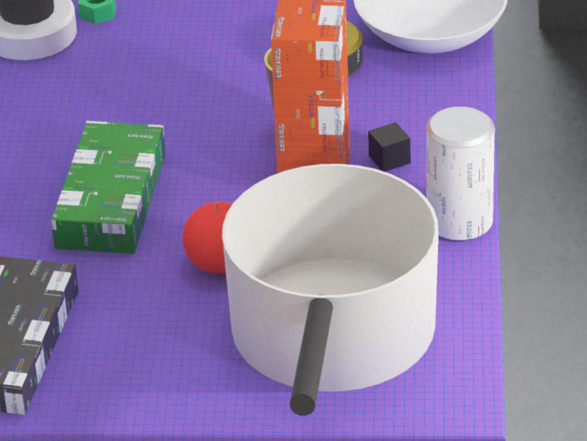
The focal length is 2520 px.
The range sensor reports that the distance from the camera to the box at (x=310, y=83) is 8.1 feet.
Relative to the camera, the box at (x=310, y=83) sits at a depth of 8.1 feet.
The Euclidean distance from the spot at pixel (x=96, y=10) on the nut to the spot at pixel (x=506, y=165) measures 4.3 feet.
